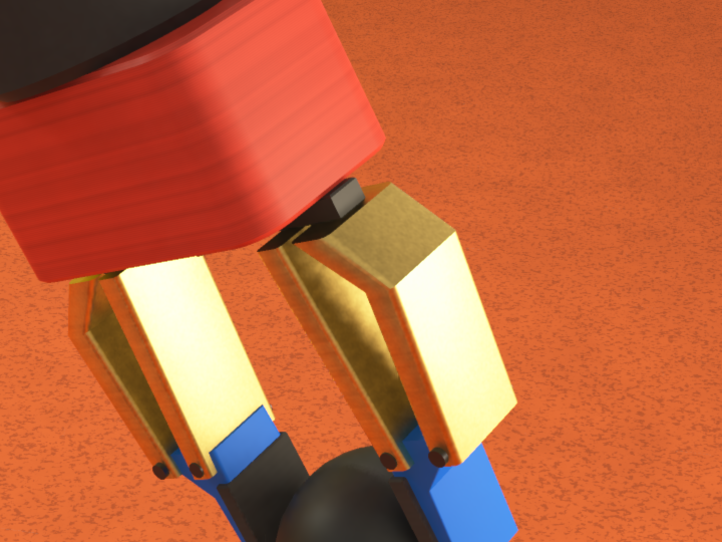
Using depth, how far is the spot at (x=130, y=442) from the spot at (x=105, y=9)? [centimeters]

About 80.4 cm.

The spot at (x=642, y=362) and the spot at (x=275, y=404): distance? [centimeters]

About 28.6 cm.

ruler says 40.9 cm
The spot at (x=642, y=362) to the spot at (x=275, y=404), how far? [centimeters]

40.9 cm.

